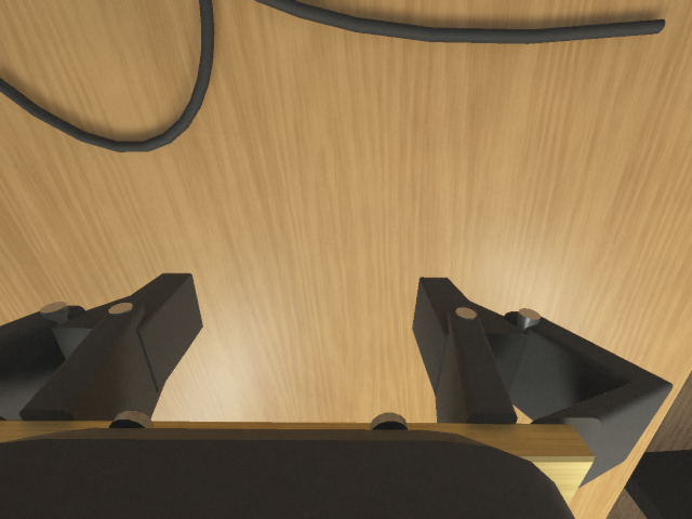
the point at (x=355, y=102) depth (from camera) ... 15.6 cm.
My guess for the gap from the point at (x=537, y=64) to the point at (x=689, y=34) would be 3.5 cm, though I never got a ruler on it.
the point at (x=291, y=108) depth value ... 15.7 cm.
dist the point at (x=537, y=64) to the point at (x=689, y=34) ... 7 cm.
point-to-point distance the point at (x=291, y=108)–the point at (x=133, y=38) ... 7.7 cm.
